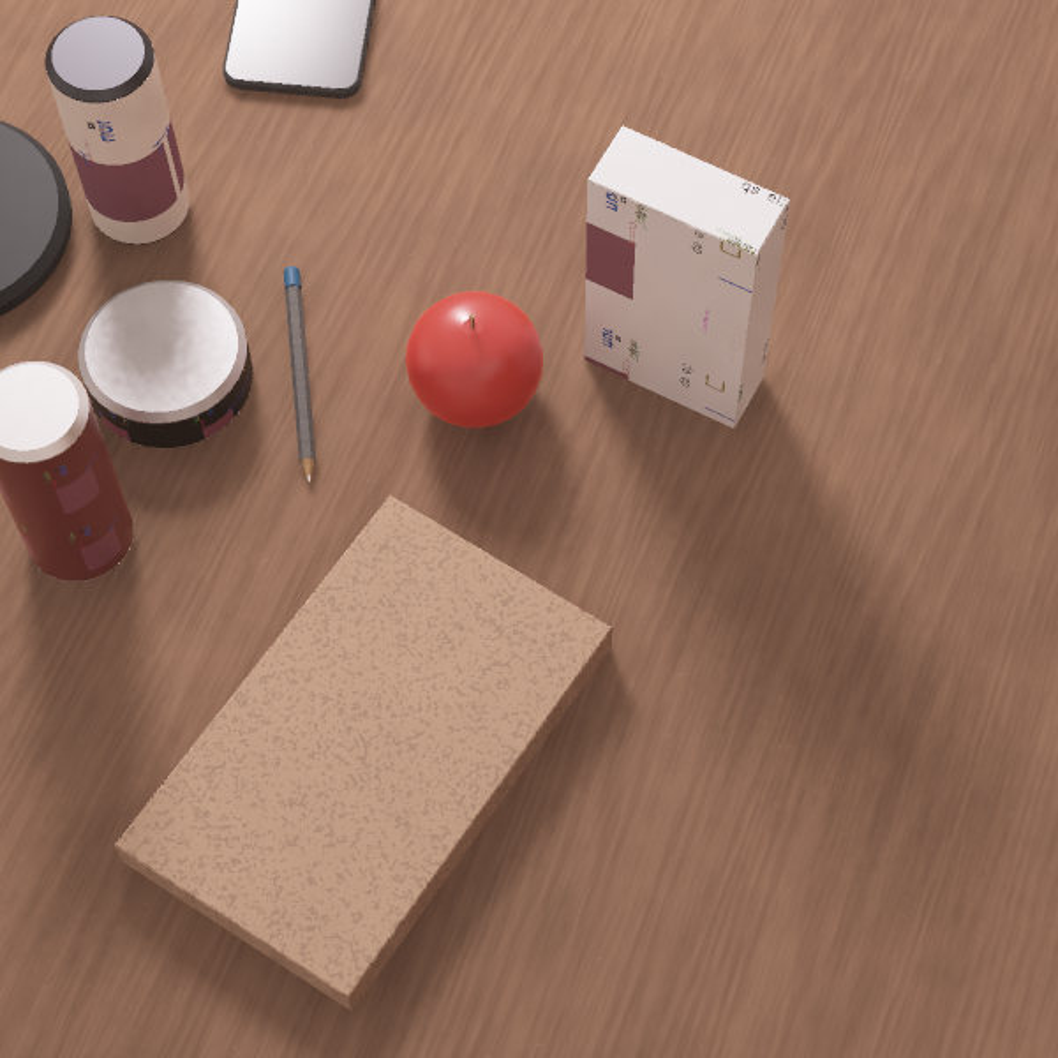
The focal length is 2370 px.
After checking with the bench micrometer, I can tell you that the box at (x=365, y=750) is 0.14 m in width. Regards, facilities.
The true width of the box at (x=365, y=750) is 0.14 m.
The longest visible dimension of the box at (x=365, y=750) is 0.228 m.
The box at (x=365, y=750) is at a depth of 1.161 m.
